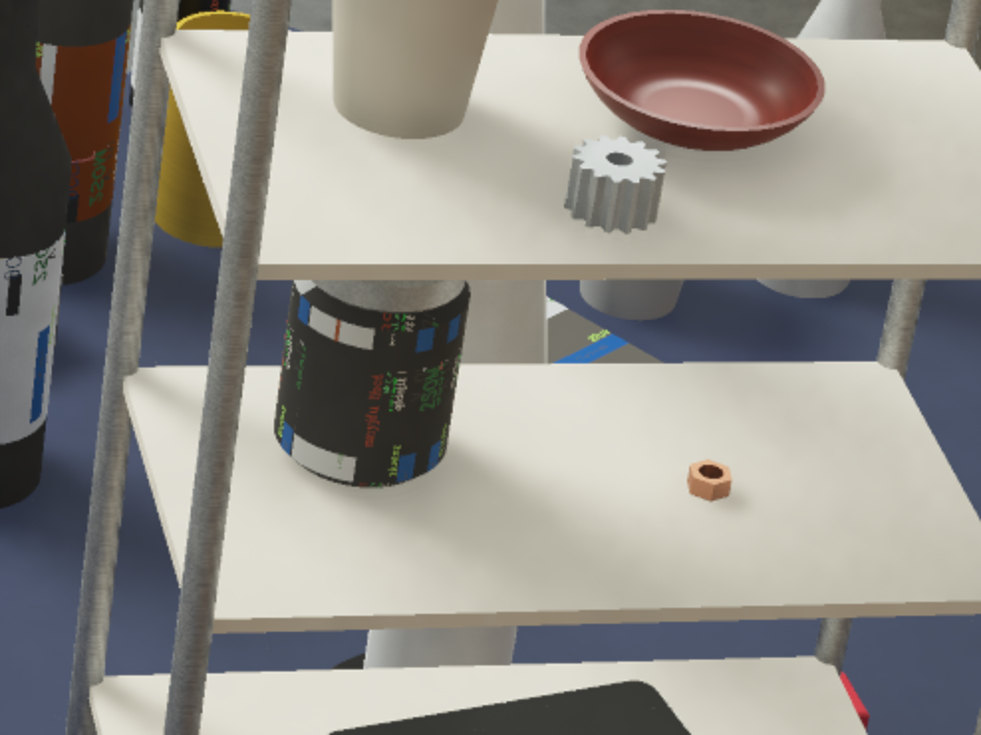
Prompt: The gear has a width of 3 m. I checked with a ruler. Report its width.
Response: It looks closer to 3 centimetres, so I'd double-check that 3 m.

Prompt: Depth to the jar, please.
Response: 174 centimetres

